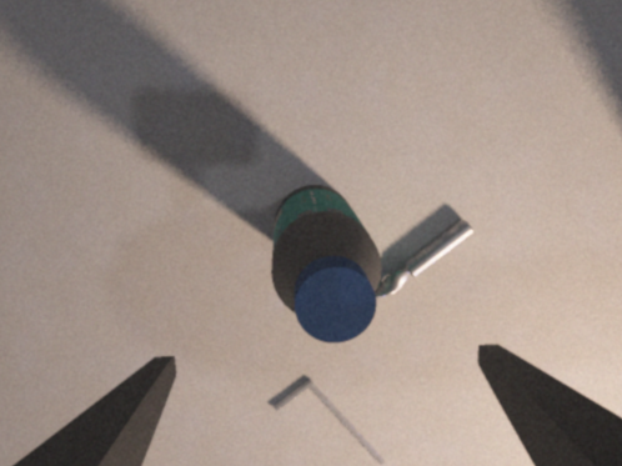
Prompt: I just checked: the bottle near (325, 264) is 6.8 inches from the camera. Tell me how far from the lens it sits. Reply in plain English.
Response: It's 6.8 inches away.

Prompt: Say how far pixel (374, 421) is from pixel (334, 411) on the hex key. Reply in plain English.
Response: Straight line: 1.2 inches.

